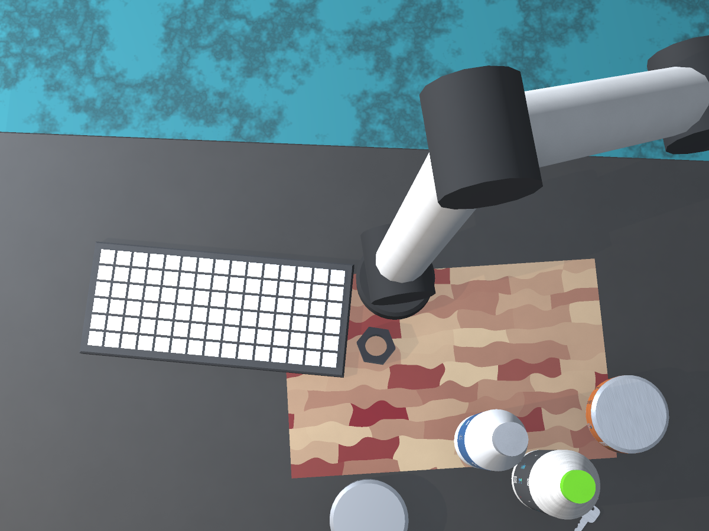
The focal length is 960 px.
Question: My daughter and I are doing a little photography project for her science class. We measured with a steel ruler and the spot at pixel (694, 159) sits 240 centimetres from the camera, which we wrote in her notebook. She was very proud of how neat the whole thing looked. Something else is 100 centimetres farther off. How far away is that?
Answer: 340 centimetres

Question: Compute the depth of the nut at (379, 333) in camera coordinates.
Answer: 129.4 centimetres

